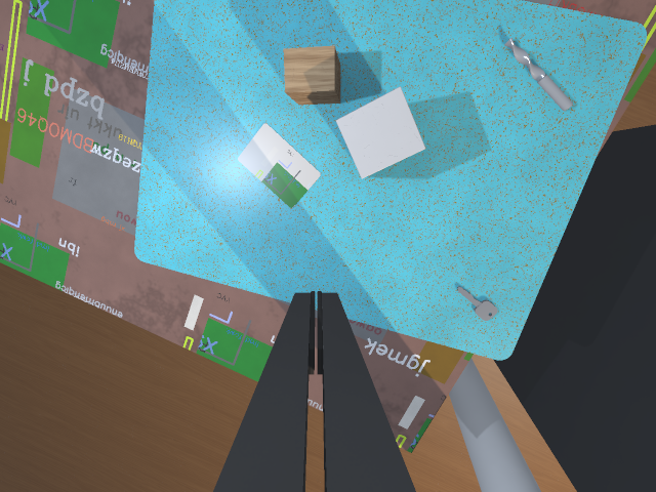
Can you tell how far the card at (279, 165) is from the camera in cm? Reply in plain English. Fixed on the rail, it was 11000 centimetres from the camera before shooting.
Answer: 11000 centimetres can't be right. It looks like about 37.3 centimetres.
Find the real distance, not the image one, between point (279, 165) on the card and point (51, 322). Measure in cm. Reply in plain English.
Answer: Roughly 186.9 centimetres.
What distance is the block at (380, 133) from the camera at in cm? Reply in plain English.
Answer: The block at (380, 133) sits about 27.2 centimetres away.
